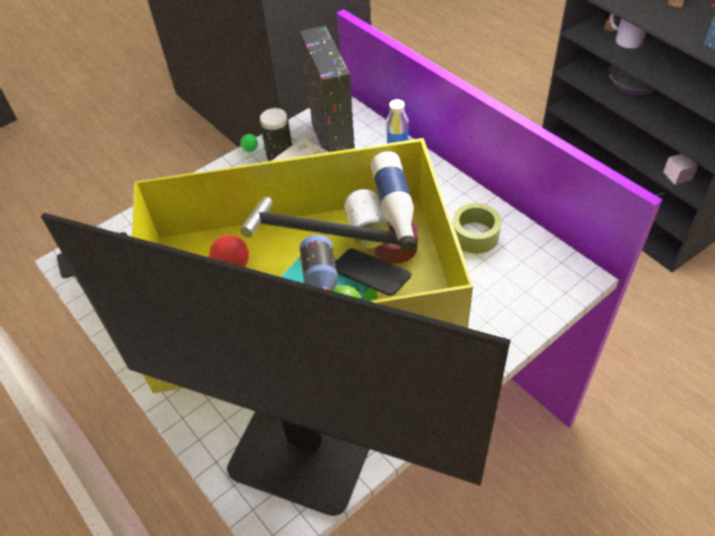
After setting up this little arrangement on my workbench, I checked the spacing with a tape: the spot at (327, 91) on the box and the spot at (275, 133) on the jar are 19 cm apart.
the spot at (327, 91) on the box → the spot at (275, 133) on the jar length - 19 cm
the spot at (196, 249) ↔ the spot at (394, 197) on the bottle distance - 47 cm
